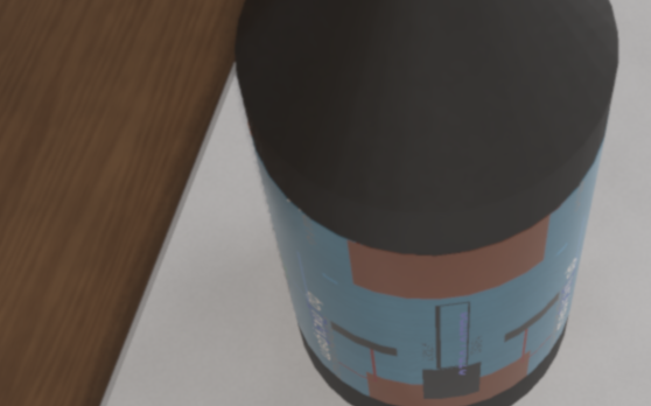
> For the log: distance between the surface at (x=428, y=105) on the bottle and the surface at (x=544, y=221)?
3.9cm
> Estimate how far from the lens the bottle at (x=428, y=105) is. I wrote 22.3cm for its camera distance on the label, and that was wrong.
21.3cm
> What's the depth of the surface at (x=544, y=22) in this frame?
21.5cm
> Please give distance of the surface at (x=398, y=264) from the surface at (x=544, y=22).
5.2cm
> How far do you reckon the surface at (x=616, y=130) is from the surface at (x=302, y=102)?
15.3cm
